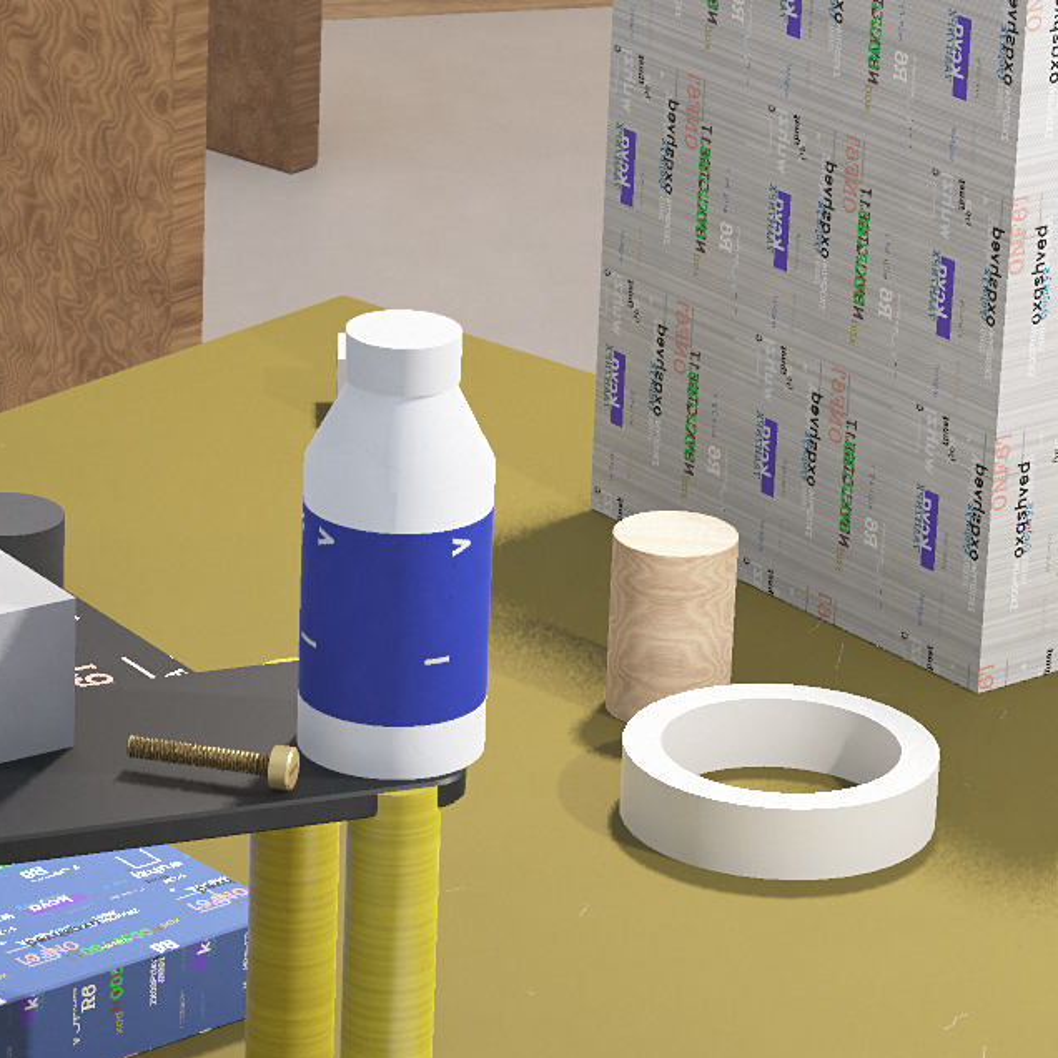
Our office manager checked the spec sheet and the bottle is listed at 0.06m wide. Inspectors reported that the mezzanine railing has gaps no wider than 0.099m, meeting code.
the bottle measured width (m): 0.06
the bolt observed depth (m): 1.92
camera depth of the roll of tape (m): 2.27
